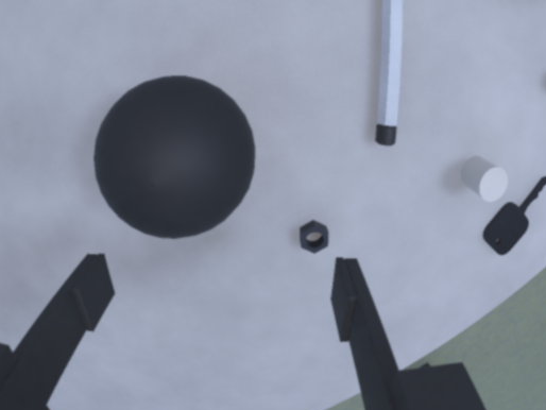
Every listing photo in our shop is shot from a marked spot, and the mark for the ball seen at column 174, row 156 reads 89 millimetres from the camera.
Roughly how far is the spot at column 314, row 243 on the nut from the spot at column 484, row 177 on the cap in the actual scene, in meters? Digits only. 0.086
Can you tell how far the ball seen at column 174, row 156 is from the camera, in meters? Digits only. 0.089
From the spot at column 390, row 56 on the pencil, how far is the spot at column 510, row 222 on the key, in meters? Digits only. 0.117
